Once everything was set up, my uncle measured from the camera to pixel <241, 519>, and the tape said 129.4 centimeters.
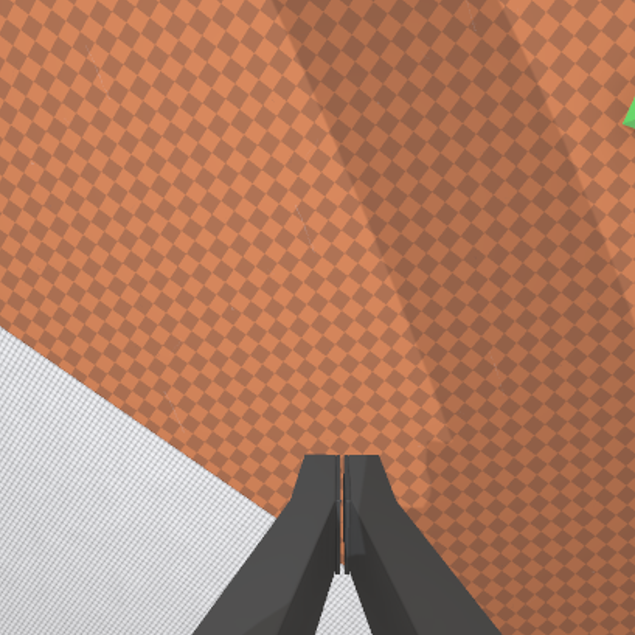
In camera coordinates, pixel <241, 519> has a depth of 129.4 centimeters.
